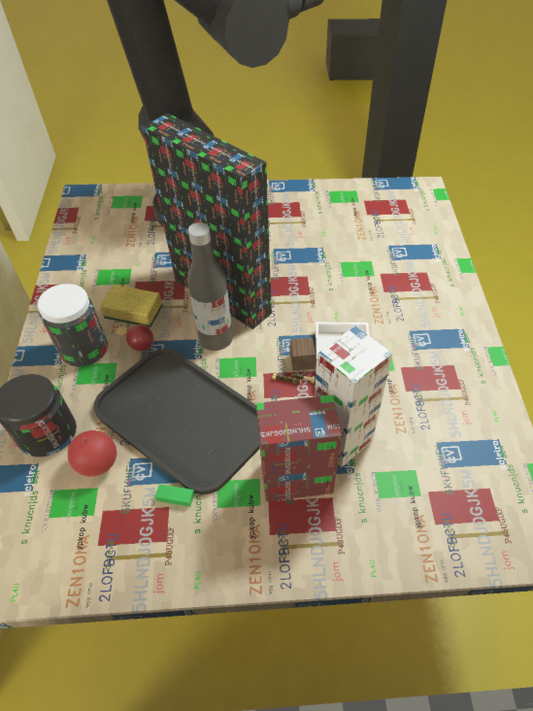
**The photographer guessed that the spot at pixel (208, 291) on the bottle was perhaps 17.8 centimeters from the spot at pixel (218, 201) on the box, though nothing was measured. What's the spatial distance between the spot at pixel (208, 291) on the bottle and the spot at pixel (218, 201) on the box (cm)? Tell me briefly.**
approx 13.2 cm

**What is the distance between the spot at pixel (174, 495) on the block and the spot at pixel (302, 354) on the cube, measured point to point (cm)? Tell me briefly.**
Around 30.5 cm.

